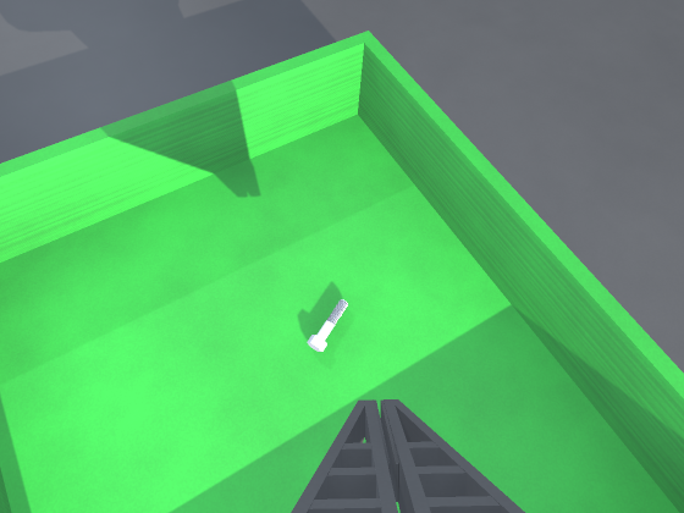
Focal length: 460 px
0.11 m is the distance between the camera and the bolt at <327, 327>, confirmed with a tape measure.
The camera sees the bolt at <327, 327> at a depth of 0.11 m.
